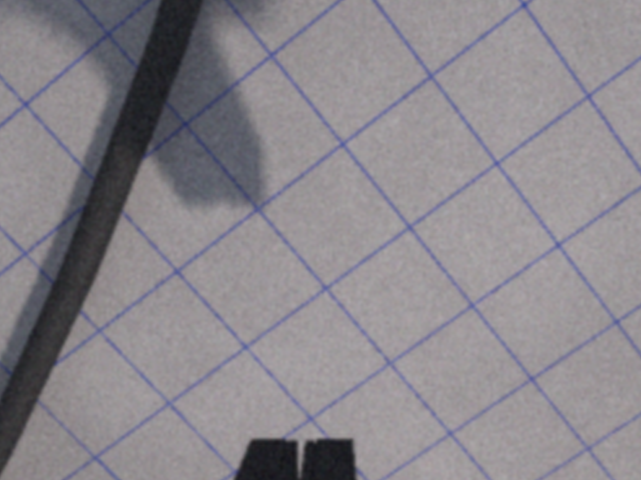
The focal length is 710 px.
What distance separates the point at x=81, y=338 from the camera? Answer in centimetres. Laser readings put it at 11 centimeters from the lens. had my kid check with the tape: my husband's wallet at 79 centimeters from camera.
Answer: 11
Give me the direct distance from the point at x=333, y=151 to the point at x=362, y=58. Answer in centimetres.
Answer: 1.3
